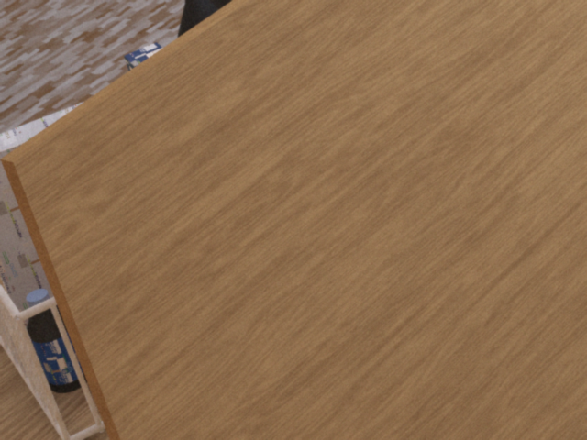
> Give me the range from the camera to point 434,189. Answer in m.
Around 2.15m.
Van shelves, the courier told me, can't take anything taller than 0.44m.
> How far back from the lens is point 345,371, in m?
The camera is 2.09m from point 345,371.
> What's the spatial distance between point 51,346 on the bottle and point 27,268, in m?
Looks like 0.16m.
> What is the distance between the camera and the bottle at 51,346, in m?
It's about 2.37m away.
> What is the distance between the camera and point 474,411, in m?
Point 474,411 sits about 2.29m away.
